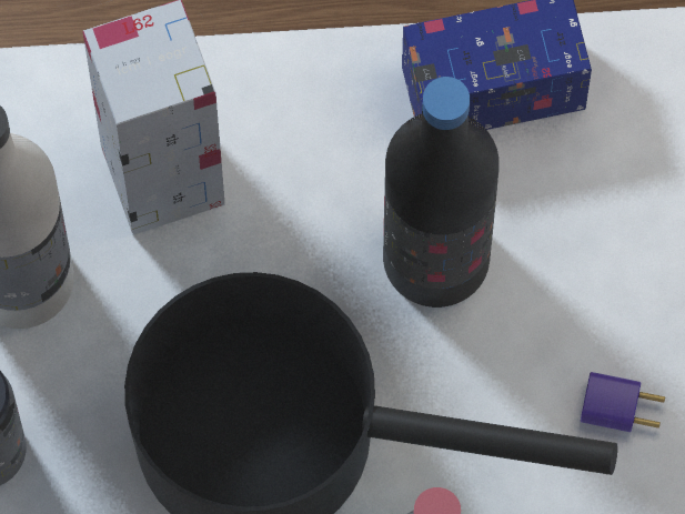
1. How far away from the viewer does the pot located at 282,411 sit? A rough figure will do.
About 9 feet.
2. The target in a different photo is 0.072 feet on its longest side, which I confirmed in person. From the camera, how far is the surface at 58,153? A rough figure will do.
About 9 feet.
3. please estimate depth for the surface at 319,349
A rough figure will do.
About 9 feet.
